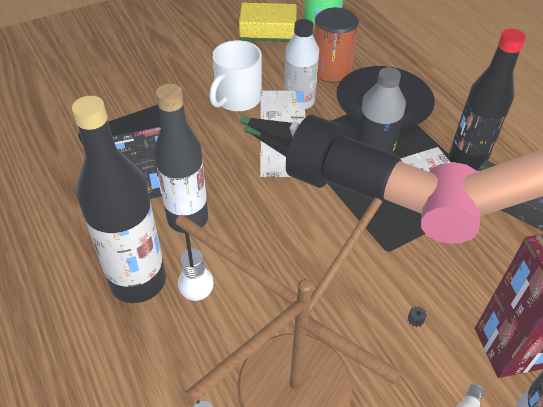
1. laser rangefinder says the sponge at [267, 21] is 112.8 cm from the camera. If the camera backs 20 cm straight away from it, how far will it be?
132.8 cm.
